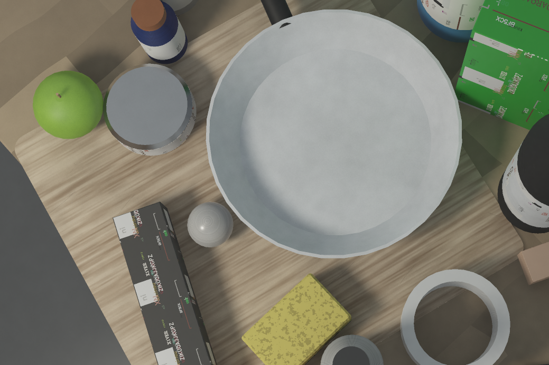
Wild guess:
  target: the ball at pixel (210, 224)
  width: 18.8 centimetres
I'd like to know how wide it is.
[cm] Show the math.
Depth ≈ 106.4 cm
Edges: (194, 240), (226, 208)
Apparent size = sqrt((226 - 194)^2 + (240 - 208)^2) = 45 px
Focal length ≈ 1150 px
Actual size = depth * apparent size / focal length = 106.4 * 45 / 1150 = 4.2 cm
